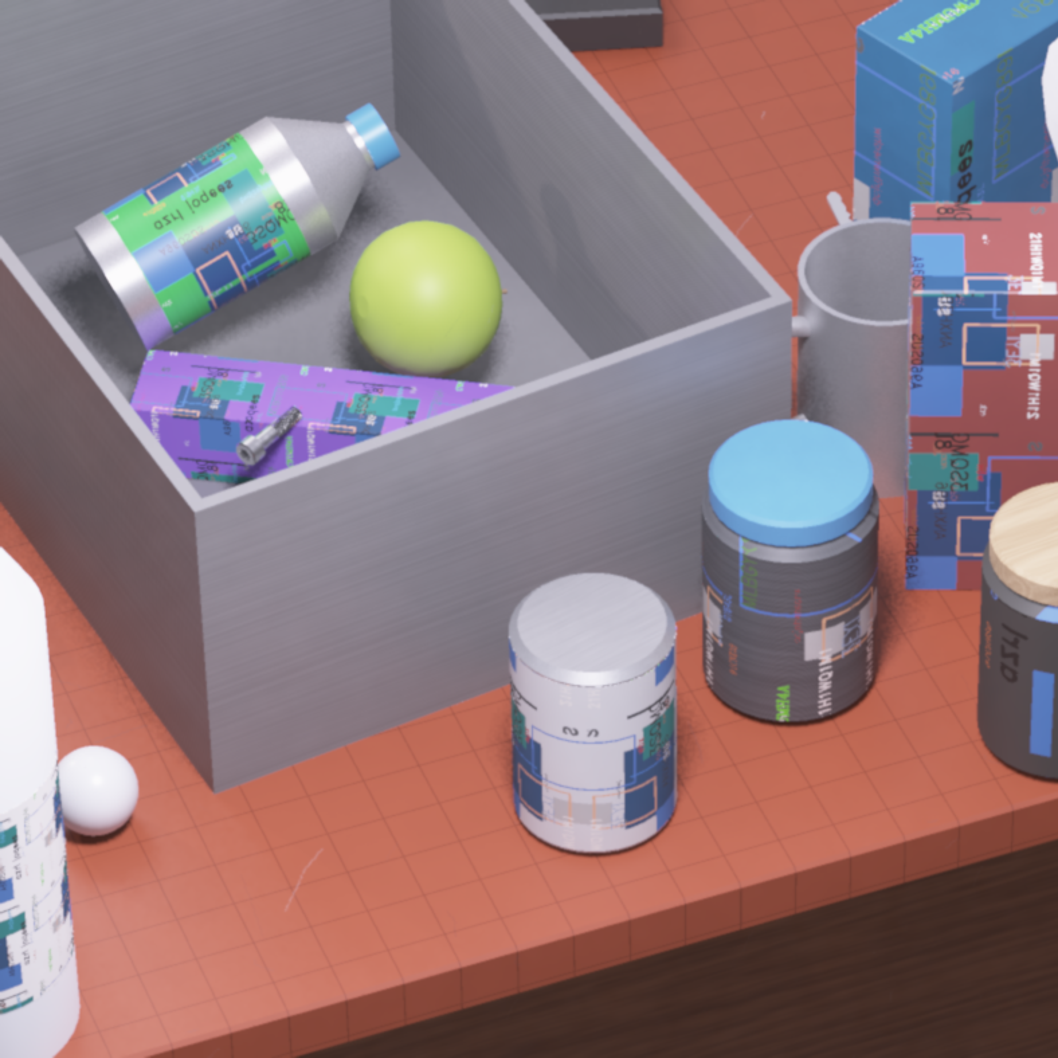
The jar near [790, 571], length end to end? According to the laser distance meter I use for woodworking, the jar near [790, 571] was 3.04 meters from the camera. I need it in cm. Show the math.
Depth = 304.0 cm (your figure)
Edges: (790, 420), (790, 721)
Size in the image = 721 - 420 = 301 px
Focal length ~ 6660 px
True size = depth * size in the image / focal length = 304.0 * 301 / 6660 = 13.7 cm
